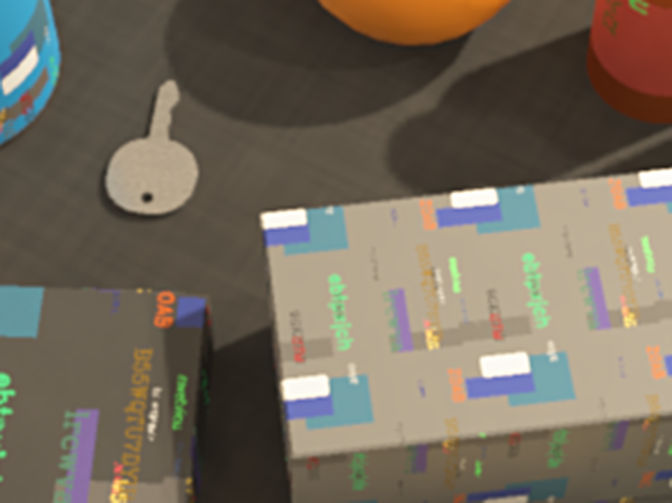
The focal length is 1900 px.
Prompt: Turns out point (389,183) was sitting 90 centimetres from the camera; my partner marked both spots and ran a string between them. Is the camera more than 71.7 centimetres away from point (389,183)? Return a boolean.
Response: True

